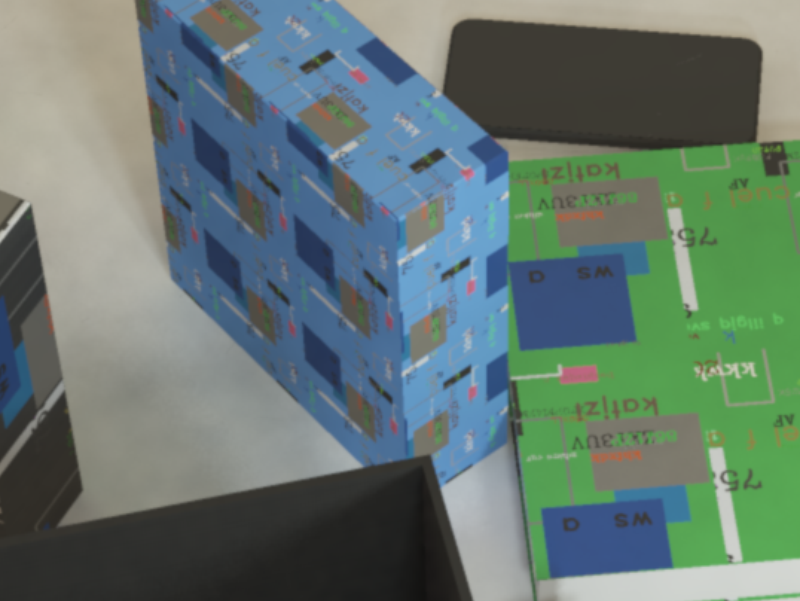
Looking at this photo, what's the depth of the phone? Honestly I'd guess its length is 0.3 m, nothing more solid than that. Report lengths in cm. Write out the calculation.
True size ≈ 16.0 cm
Opposite edges: (444, 75), (759, 98)
Apparent size = √((759 - 444)² + (98 - 75)²) = 316 px
Focal length ≈ 3170 px
Distance = focal length · true size / apparent size = 3170 · 16.0 / 316 = 160.5 cm
